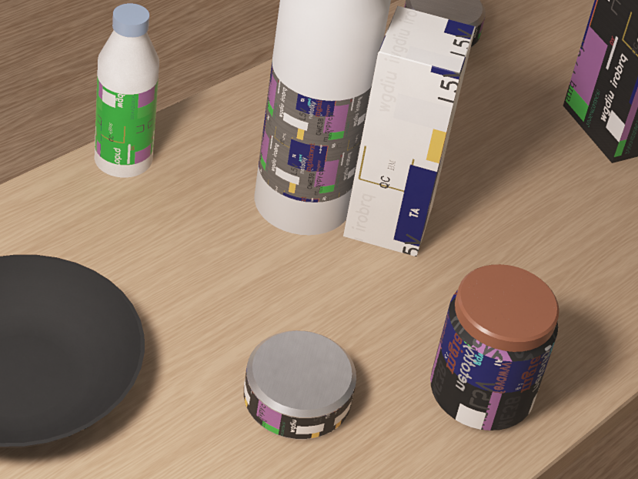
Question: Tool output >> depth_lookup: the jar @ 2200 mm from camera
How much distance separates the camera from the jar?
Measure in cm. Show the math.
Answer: Distance ≈ 220.0 cm (as stated)
No estimate is needed, so the answer is 220.0 cm.
